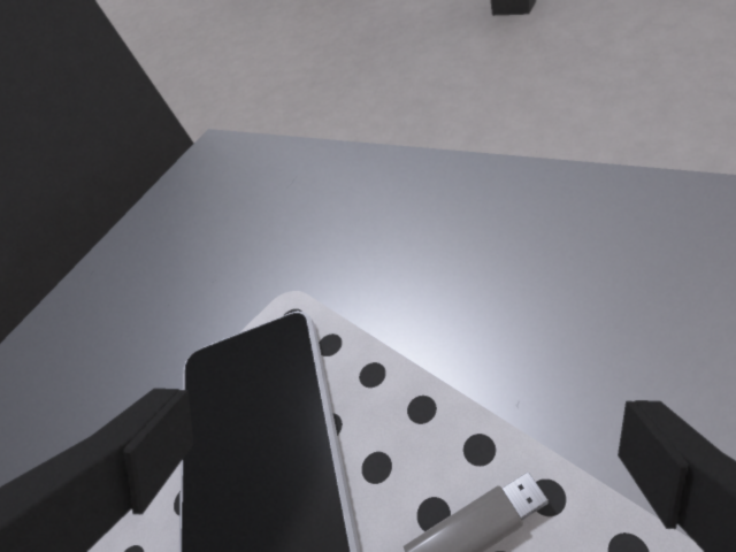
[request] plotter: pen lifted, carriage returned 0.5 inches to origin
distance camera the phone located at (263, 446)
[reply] Approx. 8.8 inches.
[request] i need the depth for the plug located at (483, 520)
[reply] Approx. 6.9 inches.
